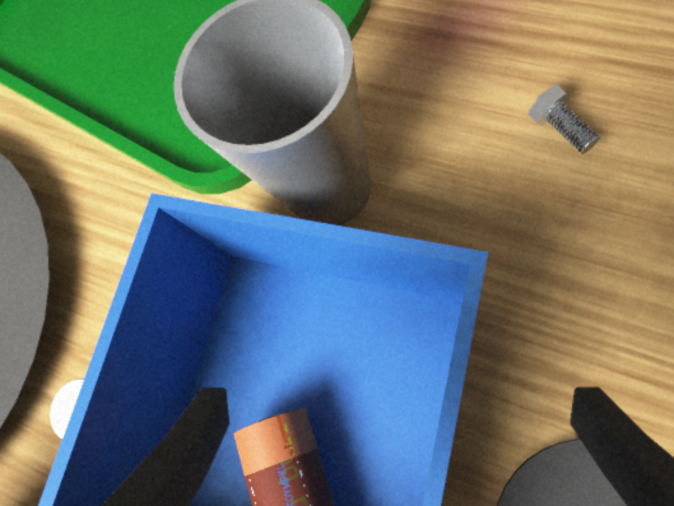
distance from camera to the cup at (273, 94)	22.8 cm
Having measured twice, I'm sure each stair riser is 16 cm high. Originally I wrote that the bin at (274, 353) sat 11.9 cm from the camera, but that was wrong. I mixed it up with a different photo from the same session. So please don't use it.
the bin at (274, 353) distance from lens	24.8 cm
